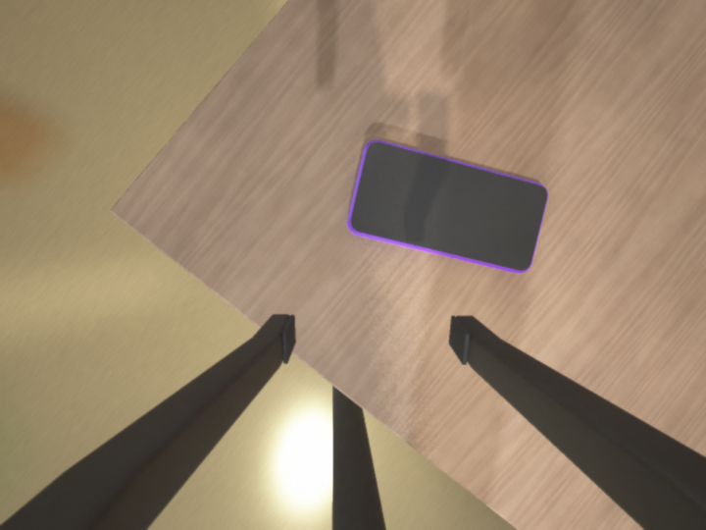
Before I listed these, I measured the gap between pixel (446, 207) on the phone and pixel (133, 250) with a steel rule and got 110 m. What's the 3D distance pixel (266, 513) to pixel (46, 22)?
188.2 cm
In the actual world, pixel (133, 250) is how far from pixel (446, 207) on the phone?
About 114 cm, going by the photo. Is 110 m a typo?
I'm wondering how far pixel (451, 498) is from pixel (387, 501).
25.5 cm
